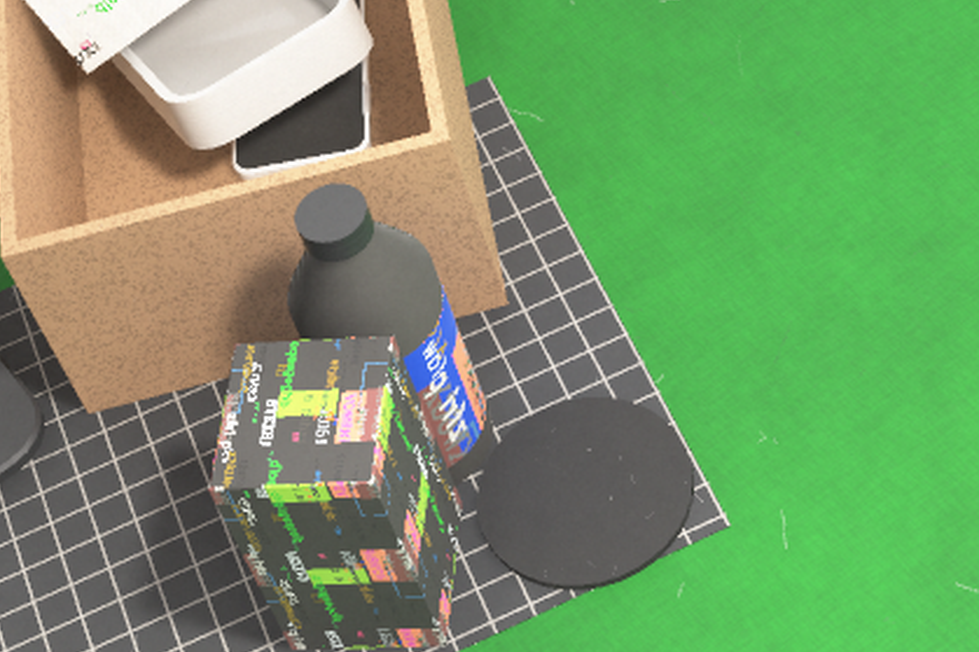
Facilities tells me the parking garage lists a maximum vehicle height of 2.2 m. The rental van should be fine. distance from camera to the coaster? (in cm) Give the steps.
Actual size ≈ 9.4 cm
Endpoints: (477, 494), (692, 494)
Size in the image = 692 − 477 = 215 px
Focal length ≈ 2910 px
Depth = focal length × actual size ÷ size in the image = 2910 × 9.4 ÷ 215 = 127.2 cm
